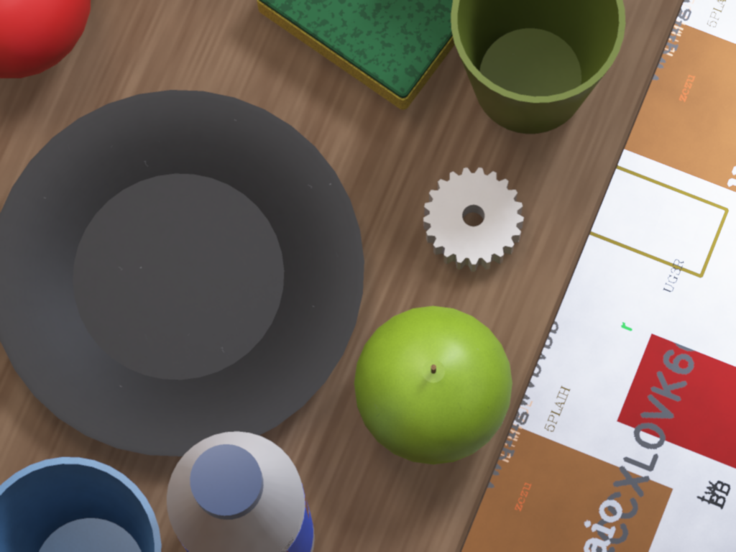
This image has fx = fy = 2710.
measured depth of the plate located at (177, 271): 1.333 metres
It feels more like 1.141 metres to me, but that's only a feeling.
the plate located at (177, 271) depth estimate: 1.333 metres
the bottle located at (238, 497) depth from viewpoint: 1.125 metres
